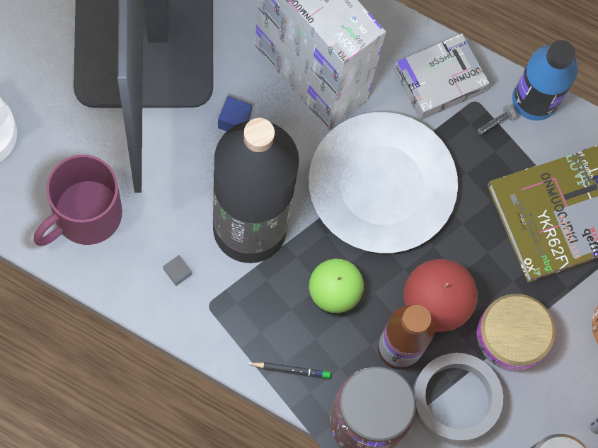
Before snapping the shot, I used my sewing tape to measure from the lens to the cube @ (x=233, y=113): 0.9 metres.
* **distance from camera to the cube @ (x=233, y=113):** 0.9 metres
